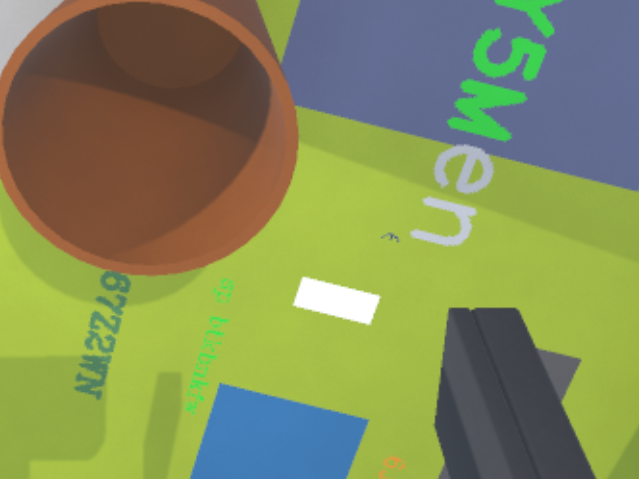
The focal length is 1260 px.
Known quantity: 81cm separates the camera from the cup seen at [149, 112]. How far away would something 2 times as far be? 162cm.
